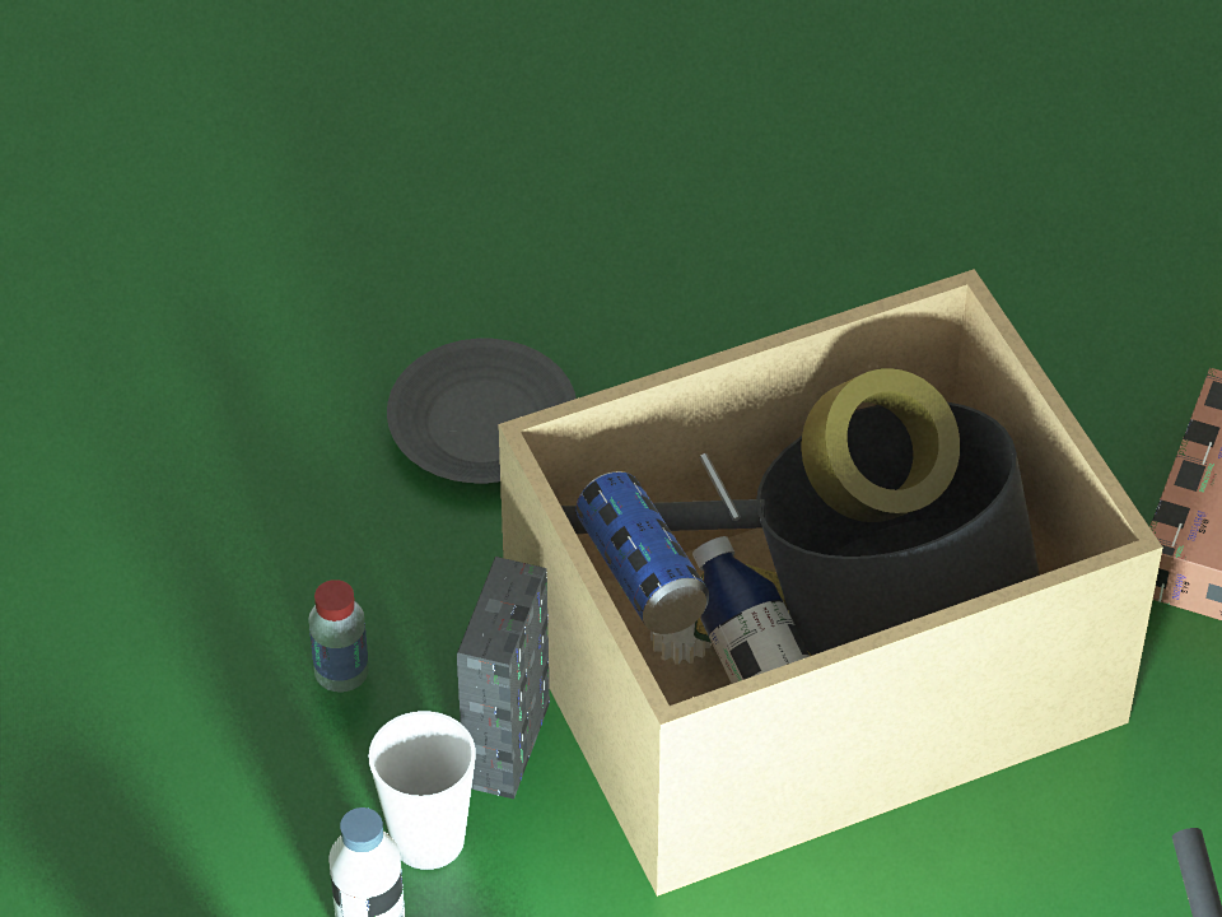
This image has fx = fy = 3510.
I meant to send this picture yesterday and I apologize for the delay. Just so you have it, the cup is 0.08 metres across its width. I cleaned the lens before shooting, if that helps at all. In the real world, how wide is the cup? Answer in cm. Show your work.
Real size: about 8.0 cm (your figure)
No estimate is needed, so the answer is 8.0 cm.
